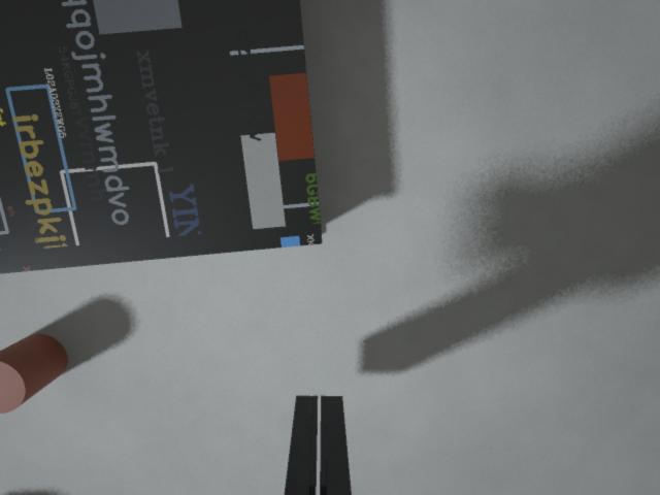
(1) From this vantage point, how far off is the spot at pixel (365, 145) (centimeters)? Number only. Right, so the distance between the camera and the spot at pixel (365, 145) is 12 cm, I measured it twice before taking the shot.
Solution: 12
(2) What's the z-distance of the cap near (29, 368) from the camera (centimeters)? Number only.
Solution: 11.4
